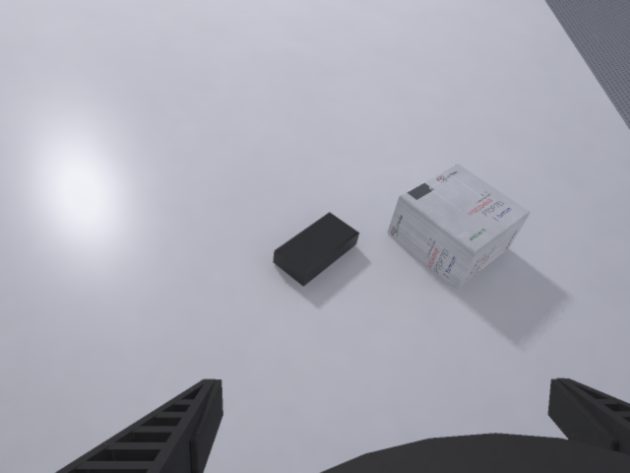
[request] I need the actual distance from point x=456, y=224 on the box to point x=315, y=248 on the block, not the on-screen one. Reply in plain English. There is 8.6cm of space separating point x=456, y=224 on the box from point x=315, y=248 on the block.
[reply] Taking depth into account, point x=456, y=224 on the box and point x=315, y=248 on the block are 8.6cm apart.
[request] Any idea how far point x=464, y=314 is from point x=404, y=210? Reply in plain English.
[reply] The vector from point x=464, y=314 to point x=404, y=210 has a length of 7.3cm.
